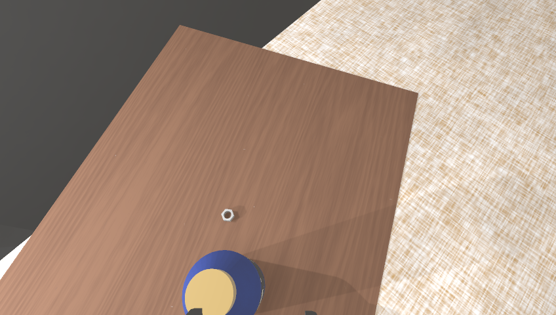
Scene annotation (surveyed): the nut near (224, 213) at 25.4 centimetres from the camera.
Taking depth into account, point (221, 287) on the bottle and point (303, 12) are 85.4 centimetres apart.
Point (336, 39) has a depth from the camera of 34.7 centimetres.
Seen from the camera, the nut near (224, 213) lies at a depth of 25.4 centimetres.
